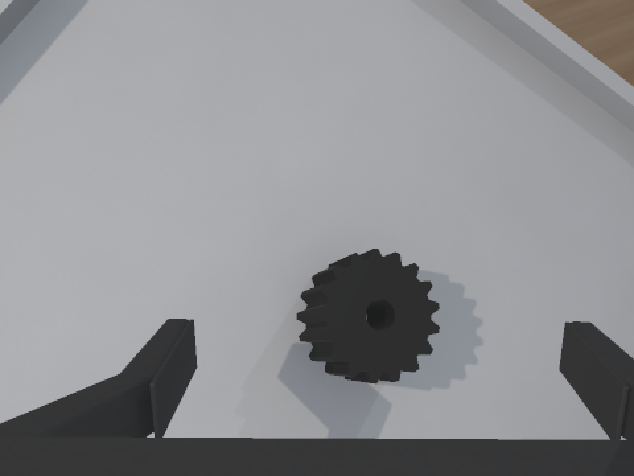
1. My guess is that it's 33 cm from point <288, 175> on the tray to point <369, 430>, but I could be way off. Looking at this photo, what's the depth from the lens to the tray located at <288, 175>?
18.4 cm.
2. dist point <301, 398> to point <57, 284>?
7.6 cm.
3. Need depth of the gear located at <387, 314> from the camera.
16.6 cm.
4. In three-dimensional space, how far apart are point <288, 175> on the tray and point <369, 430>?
8.4 cm.
